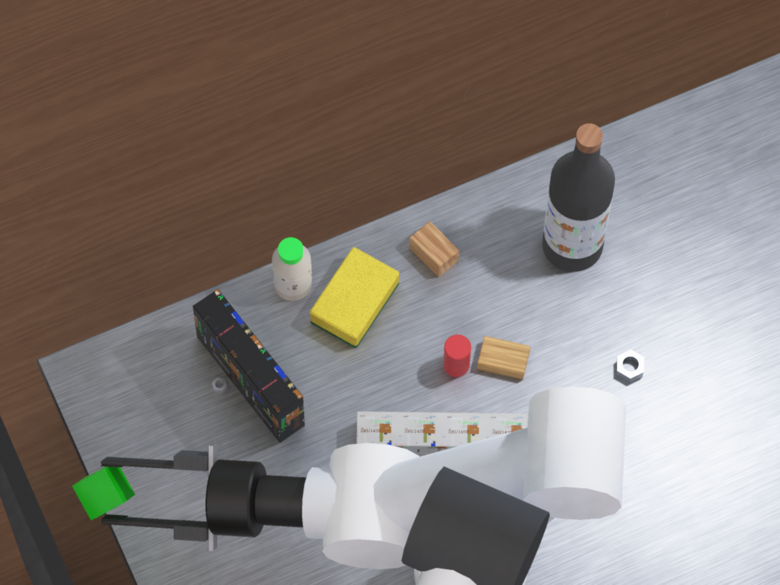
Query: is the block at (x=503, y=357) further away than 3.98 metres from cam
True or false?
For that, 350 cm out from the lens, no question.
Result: false
